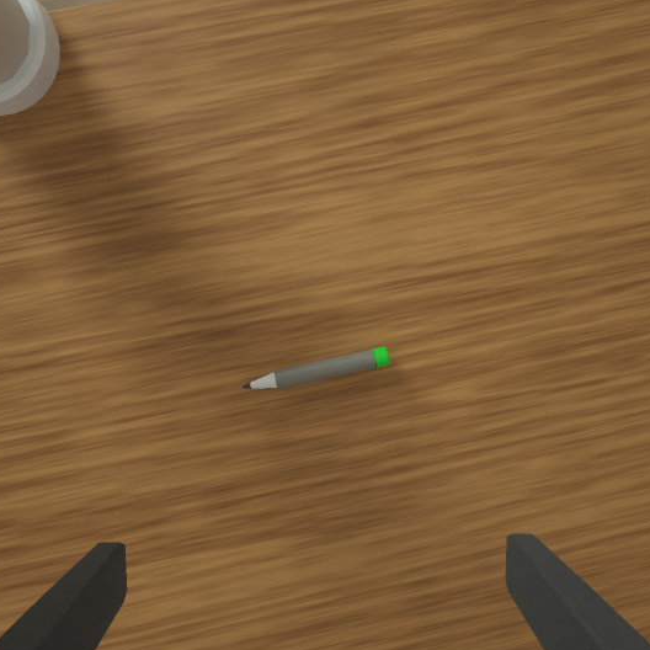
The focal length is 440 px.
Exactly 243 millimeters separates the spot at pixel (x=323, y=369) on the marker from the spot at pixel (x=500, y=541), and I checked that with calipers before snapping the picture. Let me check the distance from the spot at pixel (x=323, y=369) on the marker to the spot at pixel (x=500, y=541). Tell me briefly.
It comes to 243 millimeters.

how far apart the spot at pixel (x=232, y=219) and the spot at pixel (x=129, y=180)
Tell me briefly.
It comes to 93 millimeters.

